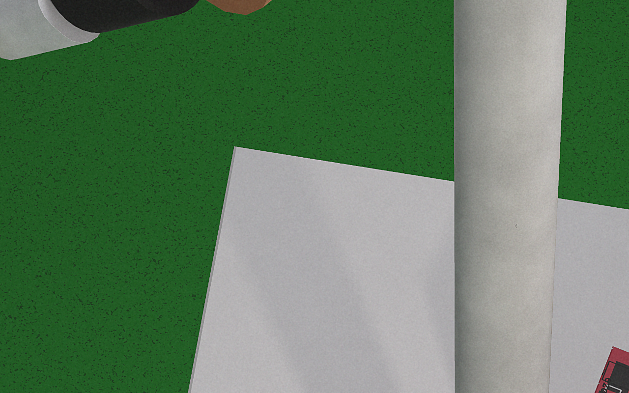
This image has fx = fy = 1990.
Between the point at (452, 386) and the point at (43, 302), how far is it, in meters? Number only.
0.96
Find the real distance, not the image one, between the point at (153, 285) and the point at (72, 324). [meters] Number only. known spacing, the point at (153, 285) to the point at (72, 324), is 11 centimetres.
0.11
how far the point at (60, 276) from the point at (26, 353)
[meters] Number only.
0.12
